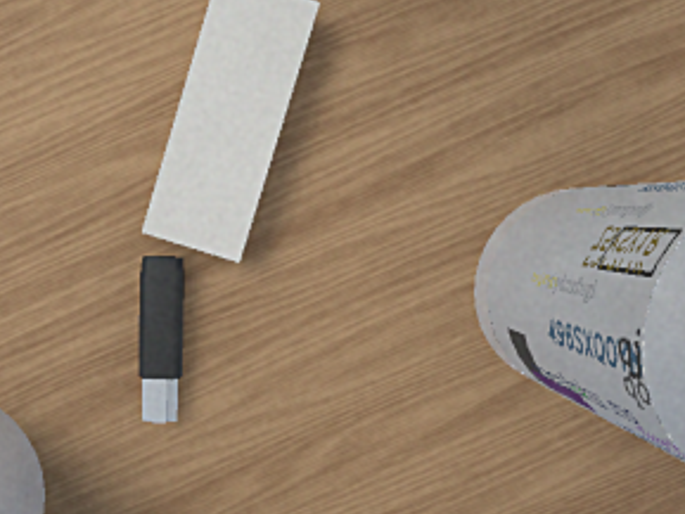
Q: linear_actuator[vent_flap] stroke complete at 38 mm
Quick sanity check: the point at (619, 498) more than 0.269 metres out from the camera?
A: Yes
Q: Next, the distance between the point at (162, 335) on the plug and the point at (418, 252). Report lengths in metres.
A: ~0.093 metres
